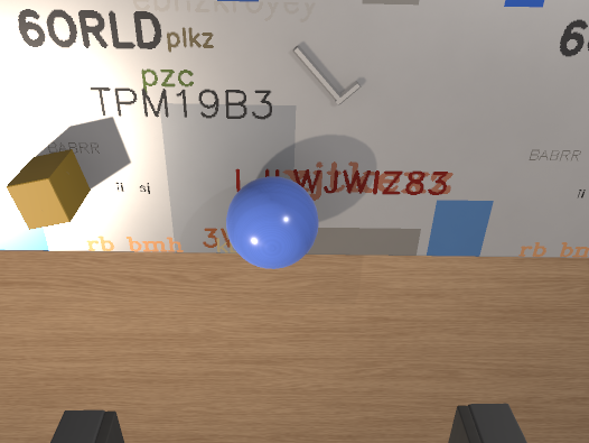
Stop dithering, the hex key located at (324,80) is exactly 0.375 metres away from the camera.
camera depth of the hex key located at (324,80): 0.375 metres
